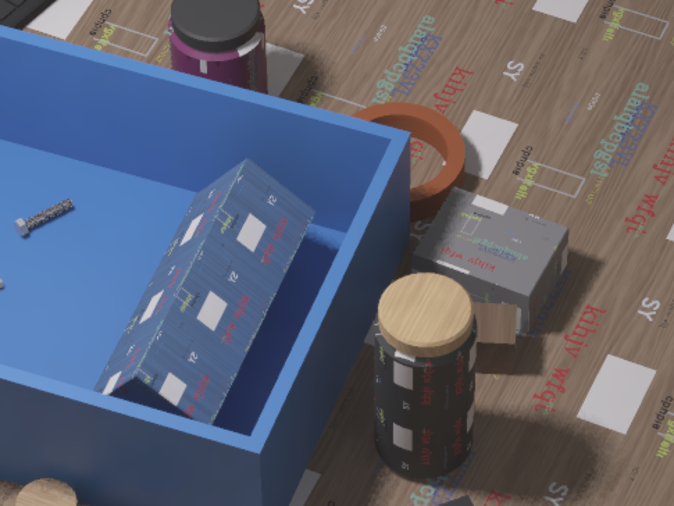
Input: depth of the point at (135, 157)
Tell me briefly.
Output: Maybe 7.4 ft.
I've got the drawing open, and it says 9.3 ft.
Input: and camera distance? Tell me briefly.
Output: That's 9.3 ft.
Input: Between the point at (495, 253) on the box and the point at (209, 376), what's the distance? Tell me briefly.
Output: 1 ft
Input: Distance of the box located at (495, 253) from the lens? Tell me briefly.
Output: The depth is 8.9 ft.
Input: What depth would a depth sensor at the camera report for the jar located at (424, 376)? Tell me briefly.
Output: It's 8.2 ft away.
